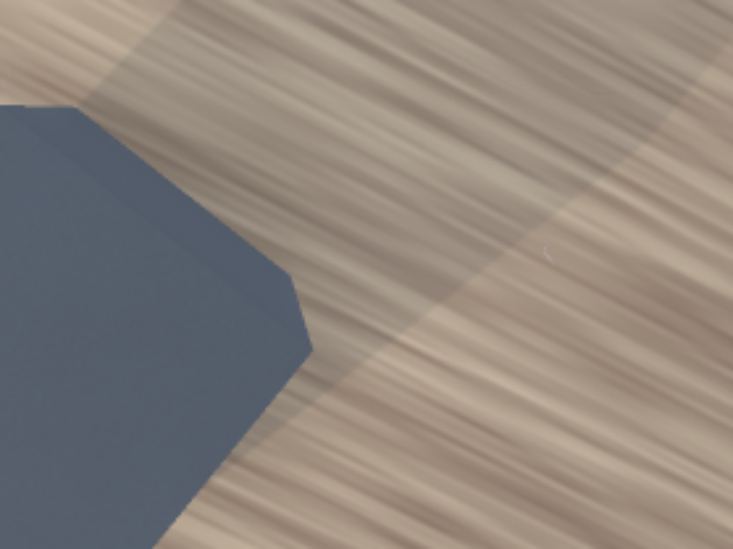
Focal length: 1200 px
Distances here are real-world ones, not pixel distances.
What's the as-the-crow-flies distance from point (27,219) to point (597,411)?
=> About 13.2cm, straight-line.
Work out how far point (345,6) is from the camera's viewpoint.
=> Close to 22.8cm.
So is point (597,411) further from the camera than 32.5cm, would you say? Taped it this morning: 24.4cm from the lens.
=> no
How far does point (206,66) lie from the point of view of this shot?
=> 22.7cm from the camera.
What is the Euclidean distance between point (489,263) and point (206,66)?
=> It comes to 6.7cm.
